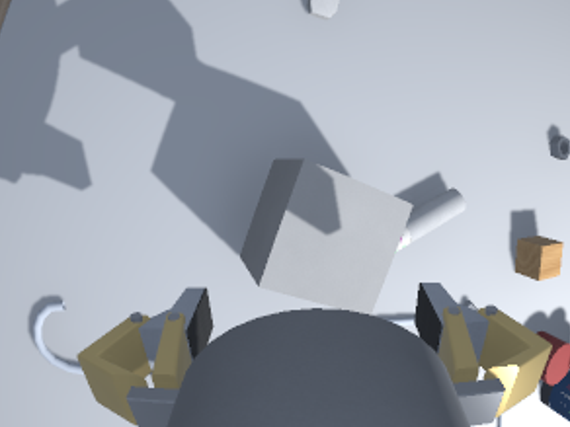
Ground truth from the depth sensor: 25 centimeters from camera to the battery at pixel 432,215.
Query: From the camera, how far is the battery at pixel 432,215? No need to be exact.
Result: 25 centimeters
